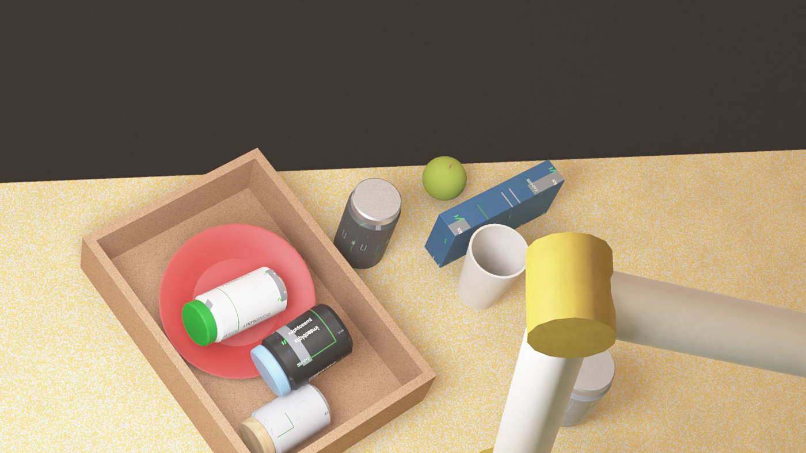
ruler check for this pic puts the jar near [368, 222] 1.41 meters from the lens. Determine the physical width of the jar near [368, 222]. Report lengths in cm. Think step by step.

Depth: about 141.0 cm (your figure)
Endpoints: (342, 214), (392, 232)
Size in the image = sqrt((392 - 342)^2 + (232 - 214)^2) = 53 px
Focal length: about 1540 px
Real size = depth * size in the image / focal length = 141.0 * 53 / 1540 = 4.9 cm
